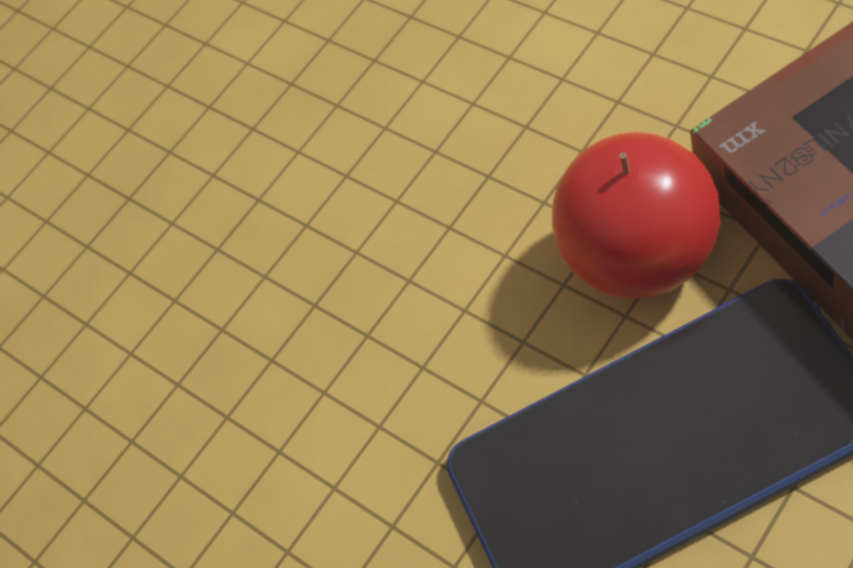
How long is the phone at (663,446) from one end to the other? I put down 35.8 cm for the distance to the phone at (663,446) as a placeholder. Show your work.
Distance from the camera: about 41.3 cm
Opposite edges: (480, 541), (847, 348)
Span in the image = sqrt((847 - 480)^2 + (541 - 348)^2) = 415 px
Focal length: about 1170 px
Real span = distance from the camera * span in the image / focal length = 41.3 * 415 / 1170 = 14.6 cm
